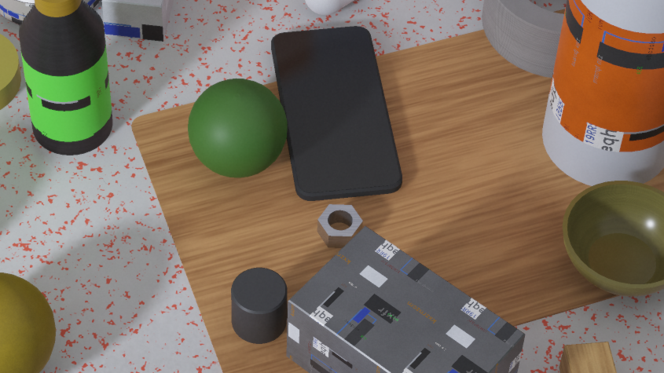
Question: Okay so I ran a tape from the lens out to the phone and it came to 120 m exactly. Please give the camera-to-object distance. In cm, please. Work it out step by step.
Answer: 120 m can't be right, so I'll go by the picture.
Real size ≈ 7.1 cm
Edge pixels: (286, 121), (385, 104)
Size in the image = √((385 − 286)² + (121 − 104)²) = 100 px
Focal length ≈ 1780 px
Distance from the camera = focal length × real size / size in the image = 1780 × 7.1 / 100 = 126.4 cm
